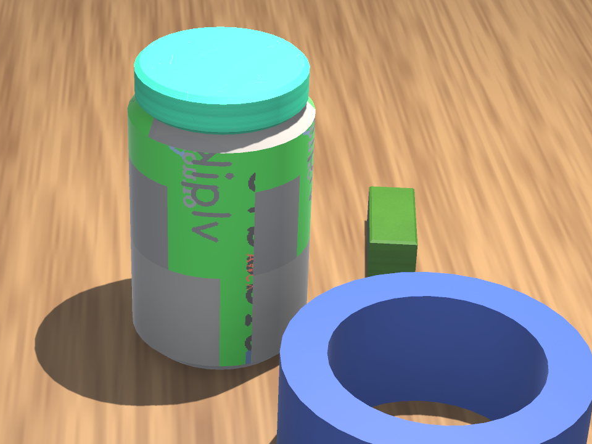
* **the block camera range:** 65.8 centimetres
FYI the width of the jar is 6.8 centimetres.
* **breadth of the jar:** 6.8 centimetres
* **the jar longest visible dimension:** 13 centimetres
